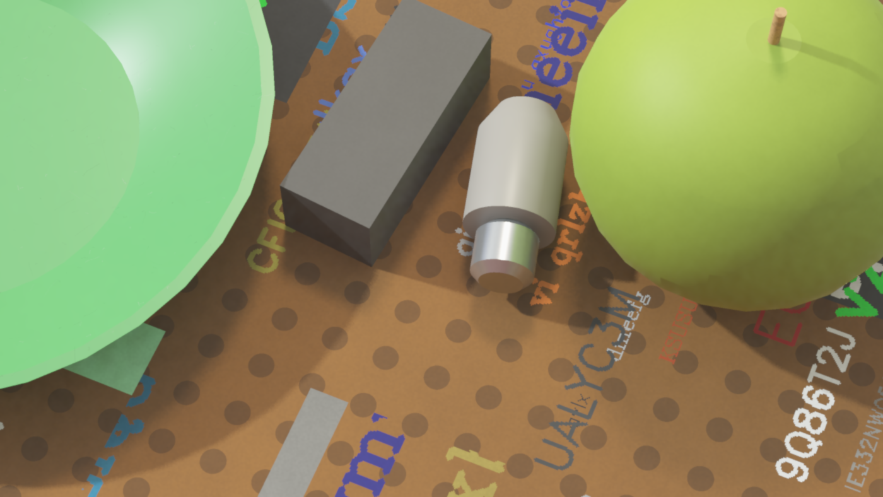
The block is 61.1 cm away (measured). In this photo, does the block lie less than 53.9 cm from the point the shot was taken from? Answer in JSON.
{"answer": false}
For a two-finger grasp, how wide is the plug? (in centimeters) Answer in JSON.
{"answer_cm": 2.7}
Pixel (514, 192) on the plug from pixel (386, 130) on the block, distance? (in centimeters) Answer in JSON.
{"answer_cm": 4.3}
